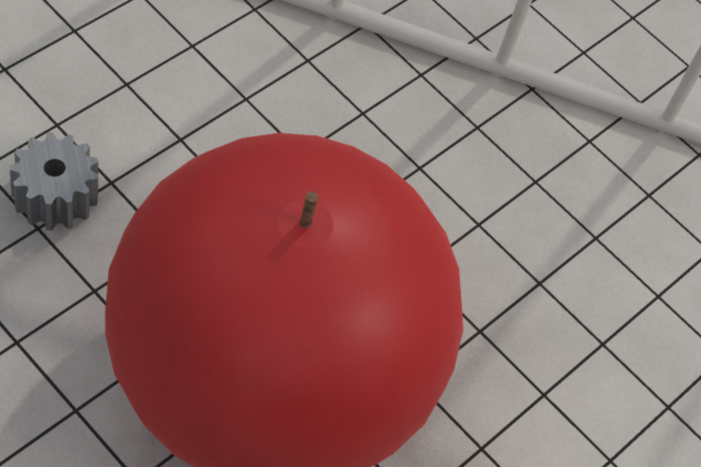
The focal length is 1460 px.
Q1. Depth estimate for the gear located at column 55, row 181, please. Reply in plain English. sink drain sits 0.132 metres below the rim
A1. 0.374 metres.

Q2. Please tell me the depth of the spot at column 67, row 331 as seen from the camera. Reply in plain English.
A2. Estimated at 0.366 metres.

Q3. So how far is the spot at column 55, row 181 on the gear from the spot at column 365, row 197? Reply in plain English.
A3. Just about 0.1 metres.

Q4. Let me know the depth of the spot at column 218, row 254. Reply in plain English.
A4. 0.301 metres.

